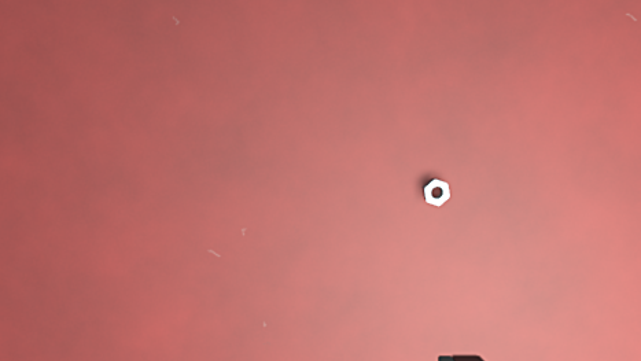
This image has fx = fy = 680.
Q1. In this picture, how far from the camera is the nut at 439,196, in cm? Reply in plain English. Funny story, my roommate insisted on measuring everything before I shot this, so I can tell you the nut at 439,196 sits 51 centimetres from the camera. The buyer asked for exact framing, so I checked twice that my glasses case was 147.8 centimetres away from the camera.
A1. The stated value is 51 centimetres.

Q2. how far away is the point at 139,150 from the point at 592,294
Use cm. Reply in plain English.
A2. It comes to 36.7 centimetres.

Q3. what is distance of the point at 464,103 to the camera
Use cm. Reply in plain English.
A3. Depth: 50.5 centimetres.

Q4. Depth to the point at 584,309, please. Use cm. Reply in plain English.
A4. 54.3 centimetres from the camera.

